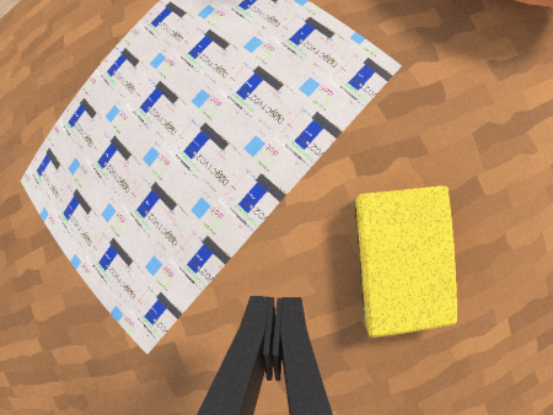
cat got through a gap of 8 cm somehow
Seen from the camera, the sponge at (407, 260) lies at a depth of 18 cm.
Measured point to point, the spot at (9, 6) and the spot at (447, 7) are 279 cm apart.
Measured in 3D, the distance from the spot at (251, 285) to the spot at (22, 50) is 37 cm.
